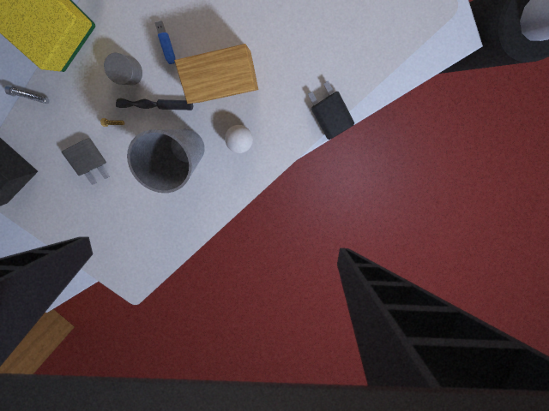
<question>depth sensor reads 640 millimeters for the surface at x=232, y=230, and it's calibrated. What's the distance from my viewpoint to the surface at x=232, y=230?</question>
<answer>No need to estimate: it's 640 millimeters.</answer>
